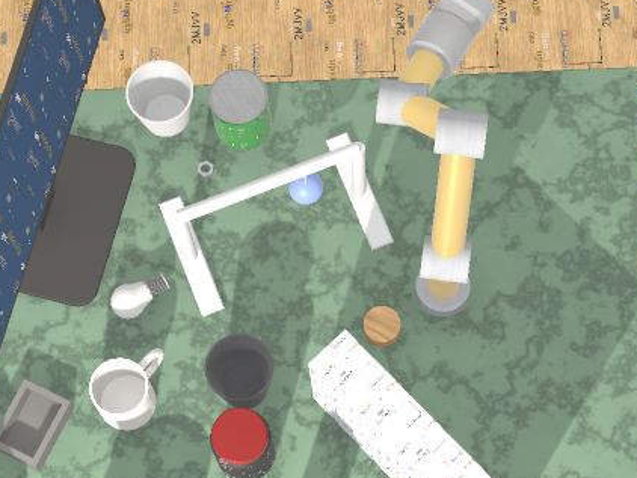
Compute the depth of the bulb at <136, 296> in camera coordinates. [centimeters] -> 249
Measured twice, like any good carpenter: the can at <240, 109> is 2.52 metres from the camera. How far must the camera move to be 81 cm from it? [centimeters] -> 171
